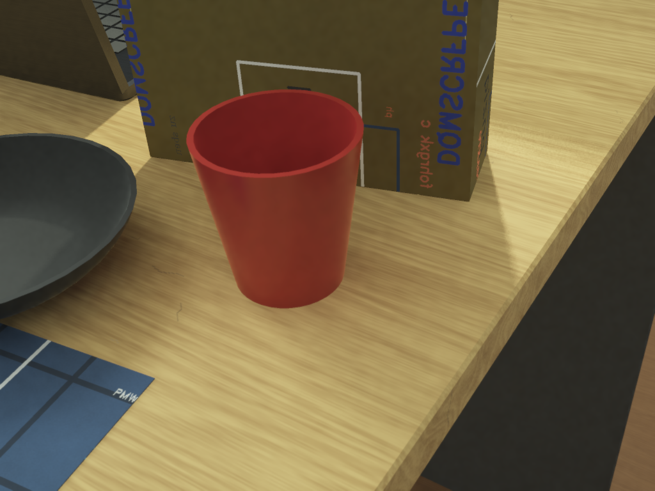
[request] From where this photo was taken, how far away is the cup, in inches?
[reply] 13.2 inches.
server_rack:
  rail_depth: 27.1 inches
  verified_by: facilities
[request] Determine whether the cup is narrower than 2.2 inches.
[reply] No.
